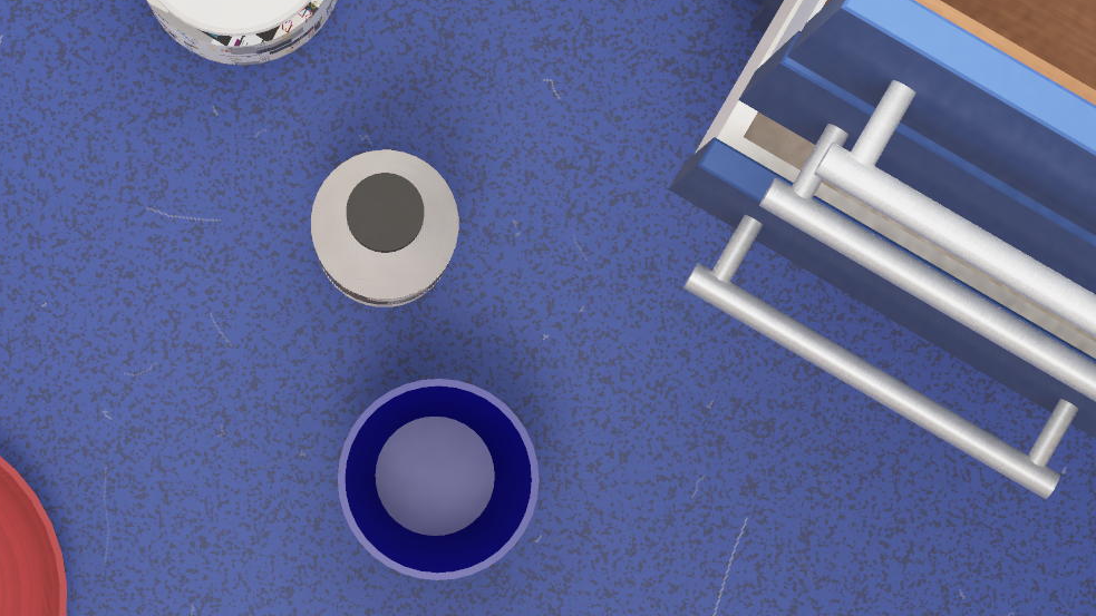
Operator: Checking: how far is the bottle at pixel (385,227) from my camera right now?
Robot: Its depth is about 1.54 metres.
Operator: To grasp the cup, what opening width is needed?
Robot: My estimate is 0.08 metres.
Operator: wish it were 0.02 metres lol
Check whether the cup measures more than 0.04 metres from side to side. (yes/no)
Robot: yes
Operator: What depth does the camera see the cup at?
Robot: Roughly 1.76 metres.
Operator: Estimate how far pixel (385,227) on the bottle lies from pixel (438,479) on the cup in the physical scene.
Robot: I'd say 0.25 metres.
